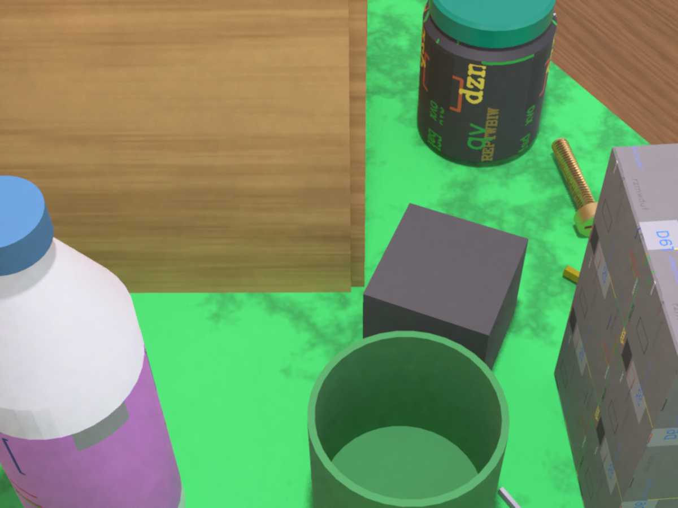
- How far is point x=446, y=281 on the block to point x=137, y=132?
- Approx. 6.1 inches.
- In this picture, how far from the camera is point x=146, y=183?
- Approx. 19.7 inches.
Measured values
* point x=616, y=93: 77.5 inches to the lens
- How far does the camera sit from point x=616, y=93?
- 77.5 inches.
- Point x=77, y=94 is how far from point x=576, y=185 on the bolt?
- Approx. 10.9 inches.
